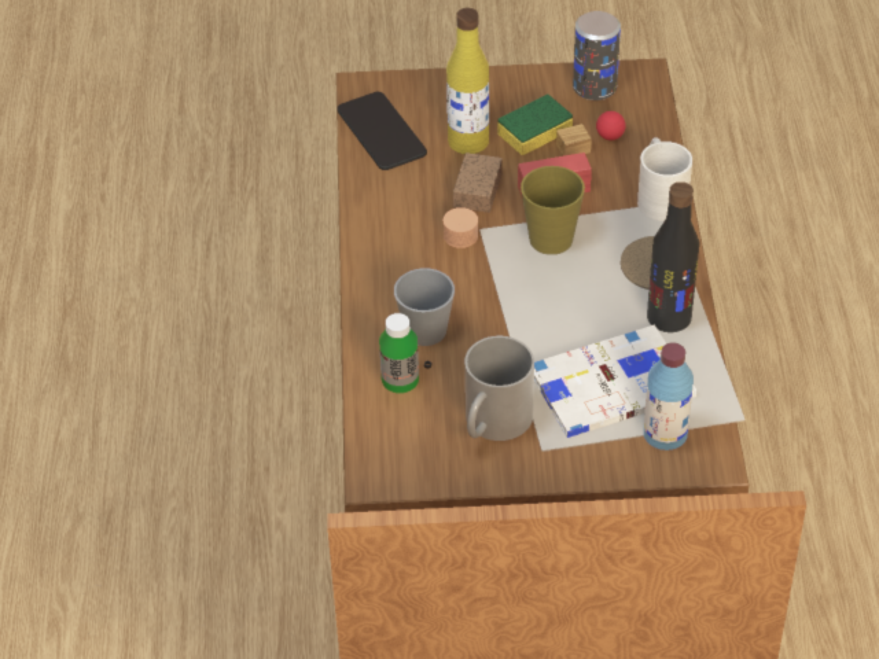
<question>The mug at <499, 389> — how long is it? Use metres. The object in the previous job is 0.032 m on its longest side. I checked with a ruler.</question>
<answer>0.13 m</answer>
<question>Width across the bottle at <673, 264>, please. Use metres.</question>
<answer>0.06 m</answer>
